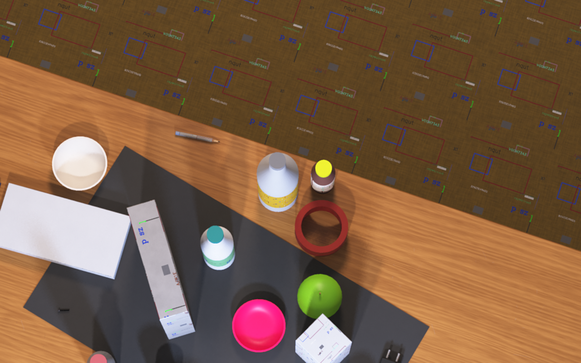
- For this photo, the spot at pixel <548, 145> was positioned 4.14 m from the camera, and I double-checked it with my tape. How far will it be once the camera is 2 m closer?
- 2.14 m
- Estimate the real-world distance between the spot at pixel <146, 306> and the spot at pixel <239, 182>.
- 0.25 m
